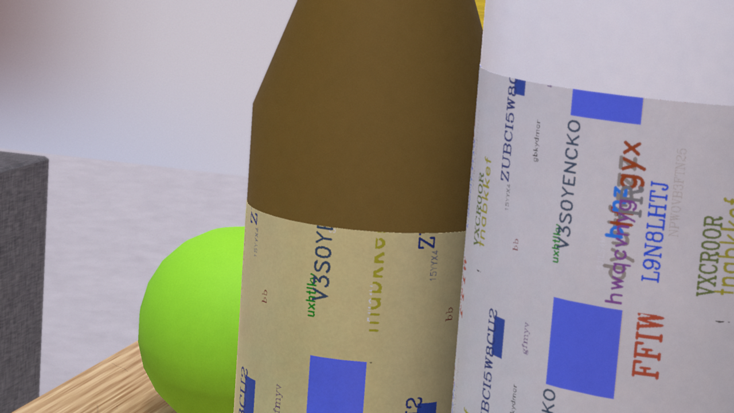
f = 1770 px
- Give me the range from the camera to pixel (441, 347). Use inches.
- 15.8 inches
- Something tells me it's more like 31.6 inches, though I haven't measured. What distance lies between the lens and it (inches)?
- 15.8 inches
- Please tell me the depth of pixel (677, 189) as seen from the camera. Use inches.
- 12.7 inches
